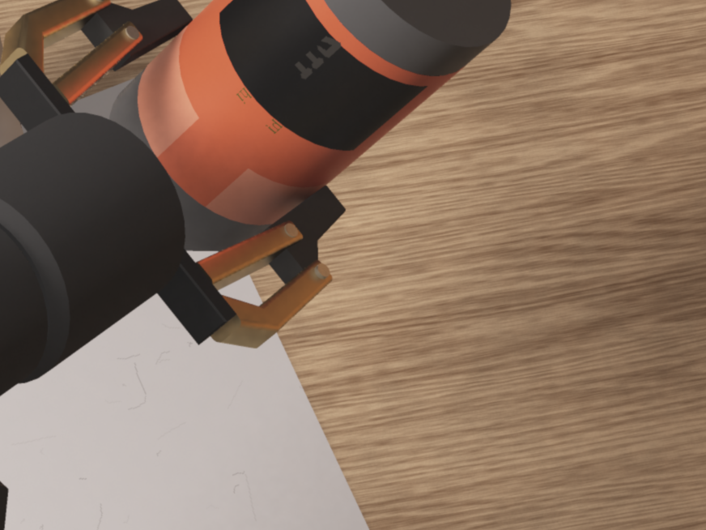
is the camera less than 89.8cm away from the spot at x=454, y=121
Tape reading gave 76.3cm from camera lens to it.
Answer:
yes
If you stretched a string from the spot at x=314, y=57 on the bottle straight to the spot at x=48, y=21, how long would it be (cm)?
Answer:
6
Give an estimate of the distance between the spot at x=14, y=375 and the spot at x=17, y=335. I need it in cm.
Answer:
1
